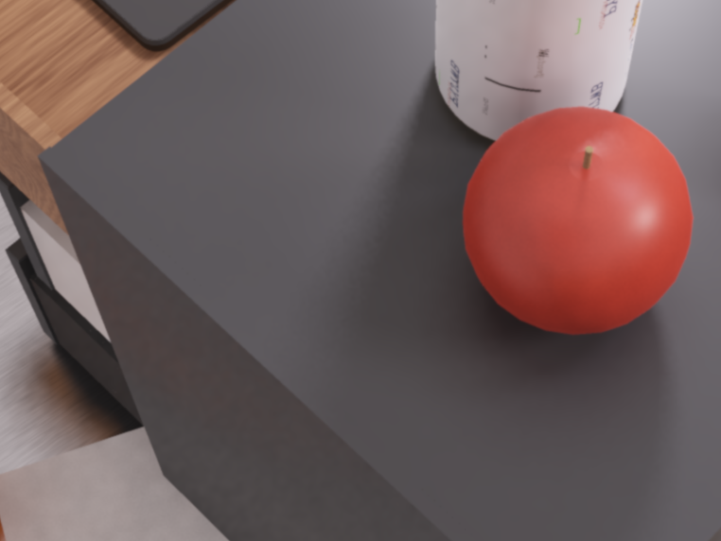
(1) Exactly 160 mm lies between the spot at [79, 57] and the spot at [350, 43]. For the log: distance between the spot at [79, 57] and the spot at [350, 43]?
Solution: 160 mm
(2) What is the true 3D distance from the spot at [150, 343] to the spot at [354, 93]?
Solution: 128 mm
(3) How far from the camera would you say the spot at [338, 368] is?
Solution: 497 mm
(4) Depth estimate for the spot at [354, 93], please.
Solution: 543 mm
